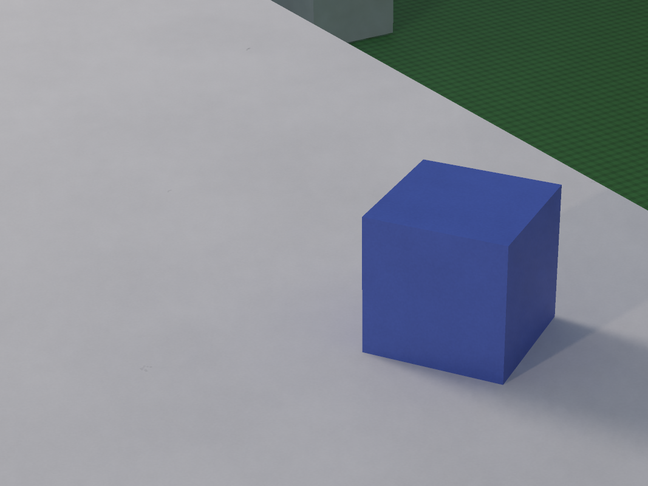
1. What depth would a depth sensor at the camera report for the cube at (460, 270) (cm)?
49.7cm
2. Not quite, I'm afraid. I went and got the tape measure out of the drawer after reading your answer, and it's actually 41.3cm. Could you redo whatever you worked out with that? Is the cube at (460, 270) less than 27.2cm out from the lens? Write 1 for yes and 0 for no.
0
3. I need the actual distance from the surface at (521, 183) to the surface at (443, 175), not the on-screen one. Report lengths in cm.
2cm
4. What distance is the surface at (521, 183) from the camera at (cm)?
43.5cm
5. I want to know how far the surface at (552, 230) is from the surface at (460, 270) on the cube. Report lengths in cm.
3.4cm
